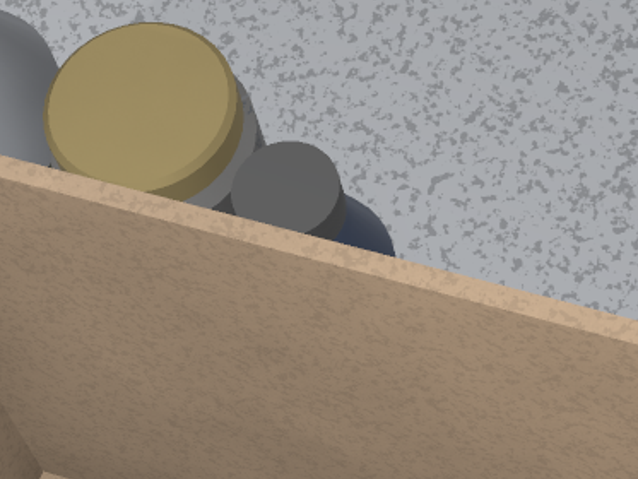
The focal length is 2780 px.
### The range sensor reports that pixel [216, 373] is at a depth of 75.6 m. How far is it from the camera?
Roughly 75.6 centimetres. The 75.6 m figure must have the wrong number or unit.

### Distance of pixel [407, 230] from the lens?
91.5 centimetres.

